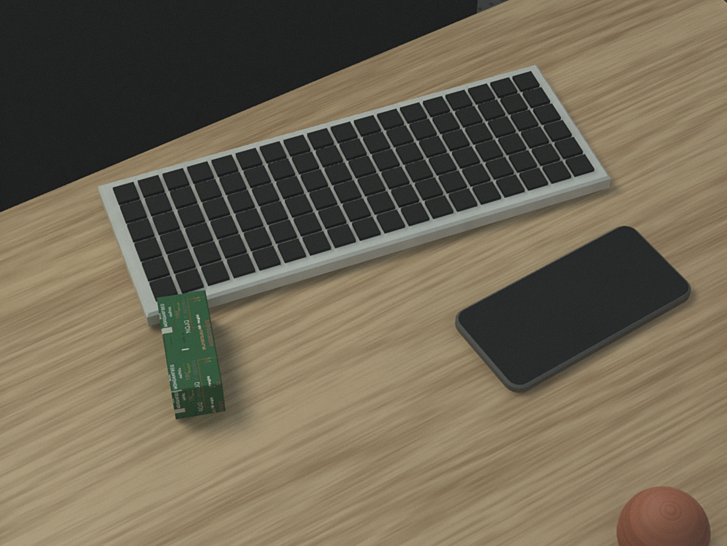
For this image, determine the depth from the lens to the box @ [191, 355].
It's about 40.4 in away.

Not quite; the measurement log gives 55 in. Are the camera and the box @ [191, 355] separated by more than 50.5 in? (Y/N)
Y

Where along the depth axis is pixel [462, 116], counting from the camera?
63.6 in from the camera.

